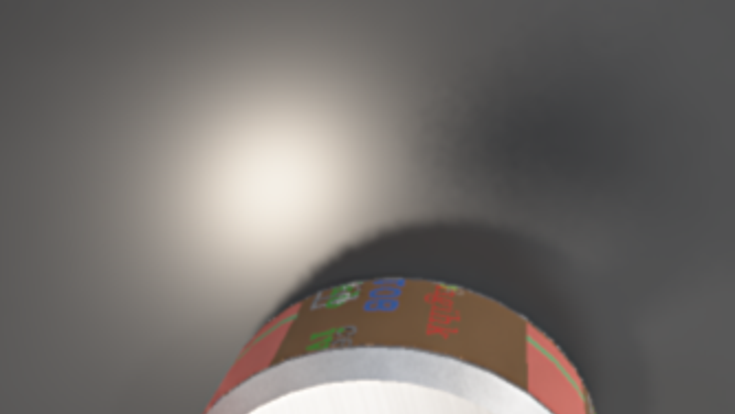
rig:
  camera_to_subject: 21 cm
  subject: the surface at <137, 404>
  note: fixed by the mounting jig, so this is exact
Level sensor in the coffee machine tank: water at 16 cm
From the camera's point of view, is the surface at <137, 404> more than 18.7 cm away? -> yes
